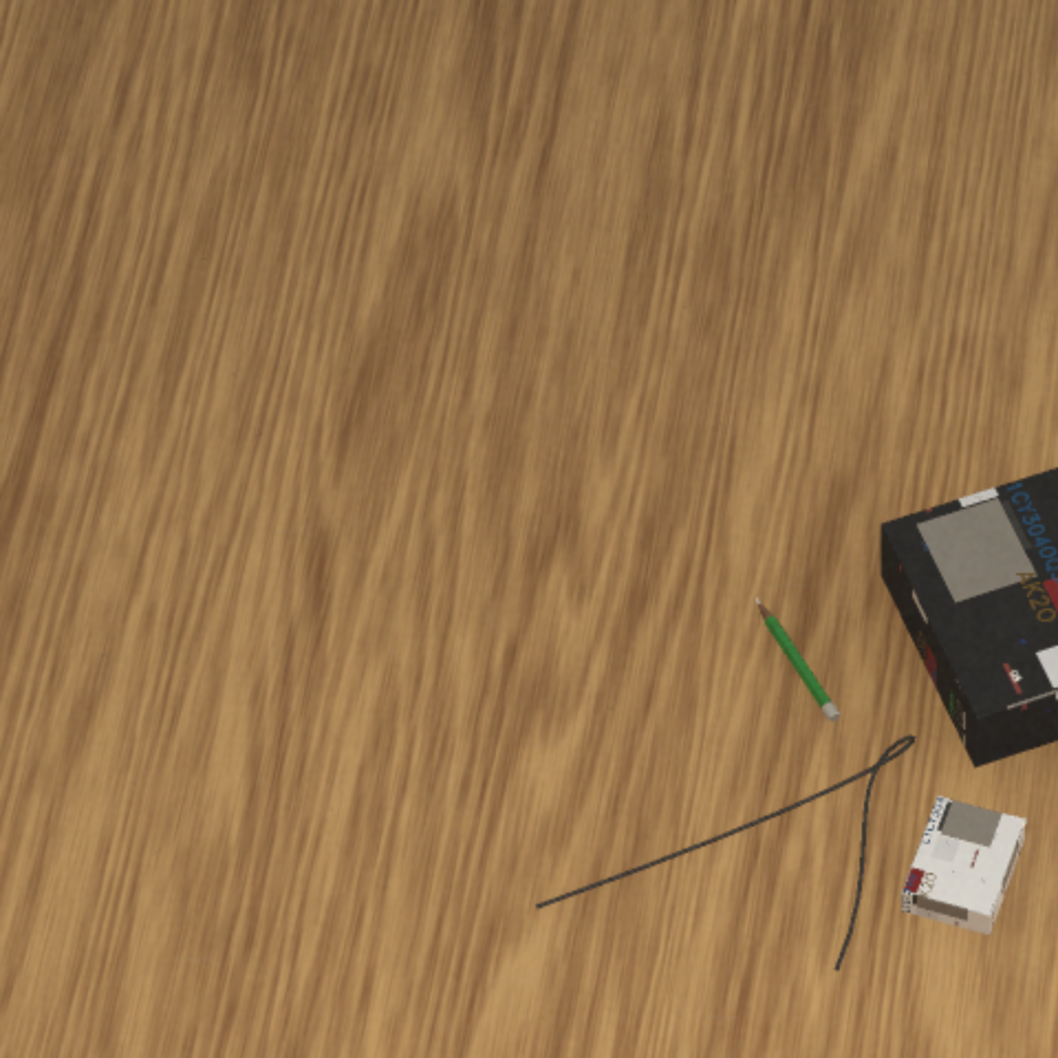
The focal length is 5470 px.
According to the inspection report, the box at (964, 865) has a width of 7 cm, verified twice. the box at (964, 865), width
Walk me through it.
Real size = 7.0 cm (as stated)
Answer: 7.0 cm
